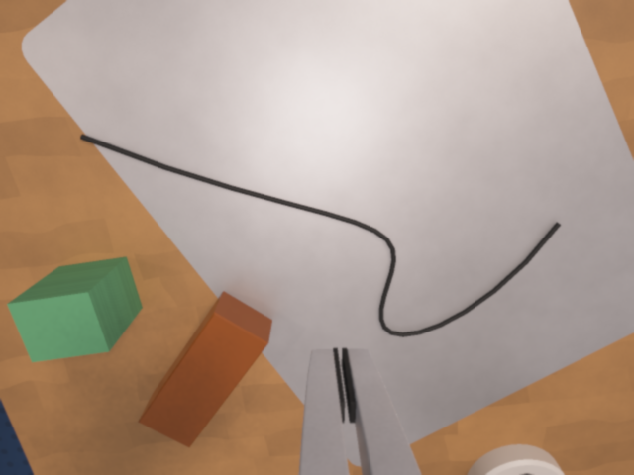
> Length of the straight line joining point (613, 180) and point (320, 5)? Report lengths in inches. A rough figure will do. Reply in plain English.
About 10 inches apart.
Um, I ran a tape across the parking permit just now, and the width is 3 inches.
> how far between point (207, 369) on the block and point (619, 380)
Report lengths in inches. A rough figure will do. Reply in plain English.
14 inches
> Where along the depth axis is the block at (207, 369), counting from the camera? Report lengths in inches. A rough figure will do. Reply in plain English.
13 inches from the camera.
